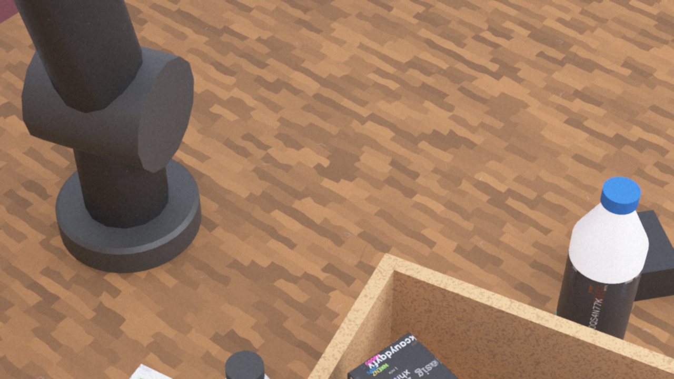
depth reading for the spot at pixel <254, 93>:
135.6 centimeters
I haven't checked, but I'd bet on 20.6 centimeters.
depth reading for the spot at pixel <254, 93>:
135.6 centimeters
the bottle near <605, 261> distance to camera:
100.4 centimeters
